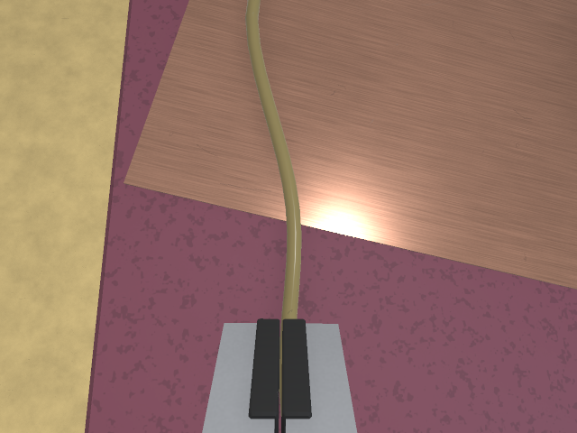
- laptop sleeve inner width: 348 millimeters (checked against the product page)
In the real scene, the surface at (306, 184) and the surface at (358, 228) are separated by 27 millimeters, point to point.
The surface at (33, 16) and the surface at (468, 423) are 1368 millimeters apart.
